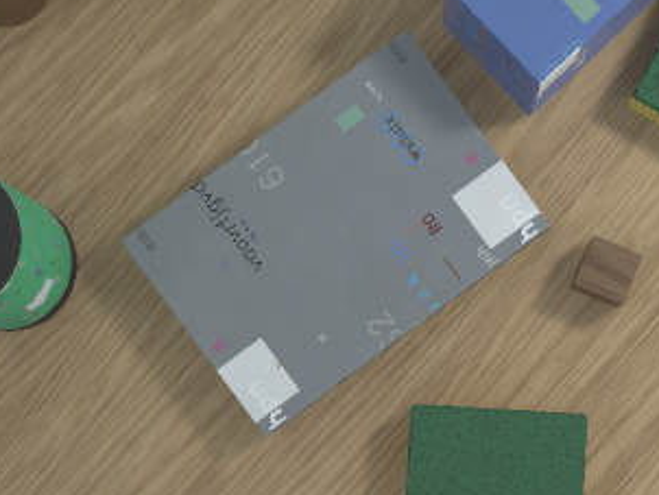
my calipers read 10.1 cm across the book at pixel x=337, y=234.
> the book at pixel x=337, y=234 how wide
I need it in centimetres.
10.1 cm
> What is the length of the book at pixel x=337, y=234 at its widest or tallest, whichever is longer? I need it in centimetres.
14.5 cm
